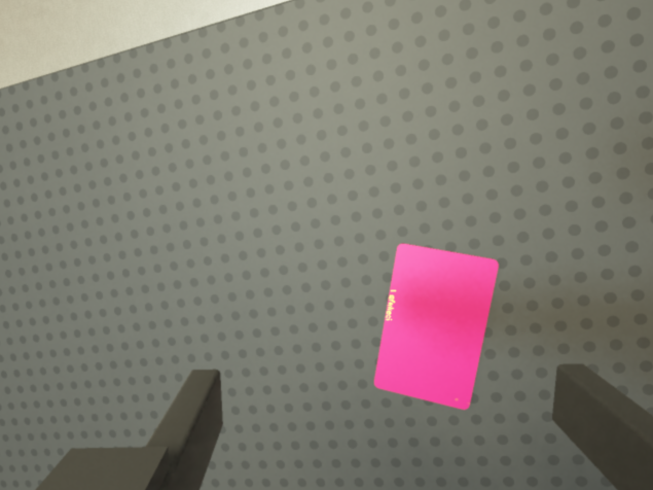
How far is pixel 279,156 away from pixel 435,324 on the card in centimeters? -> 13.1
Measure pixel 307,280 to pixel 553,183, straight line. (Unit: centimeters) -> 14.2
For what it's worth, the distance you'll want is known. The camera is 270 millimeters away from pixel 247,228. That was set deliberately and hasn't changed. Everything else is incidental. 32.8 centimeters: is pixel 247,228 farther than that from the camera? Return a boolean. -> false
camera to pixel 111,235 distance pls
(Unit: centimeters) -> 29.5
